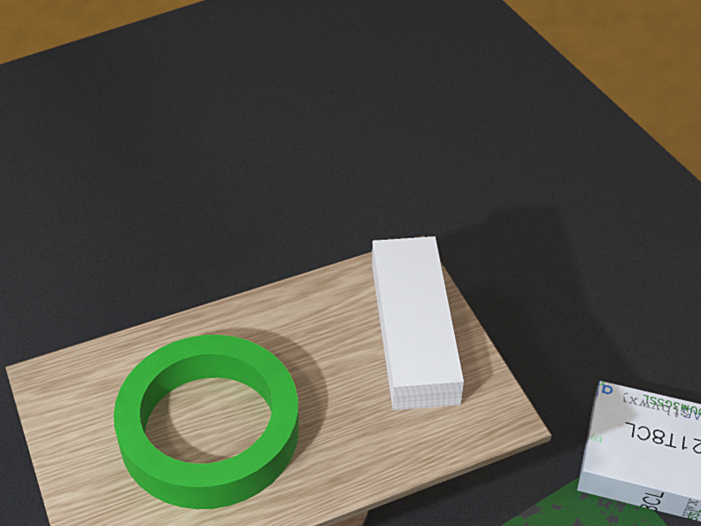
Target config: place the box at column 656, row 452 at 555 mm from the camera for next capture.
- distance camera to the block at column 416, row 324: 713 mm
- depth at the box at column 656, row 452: 774 mm
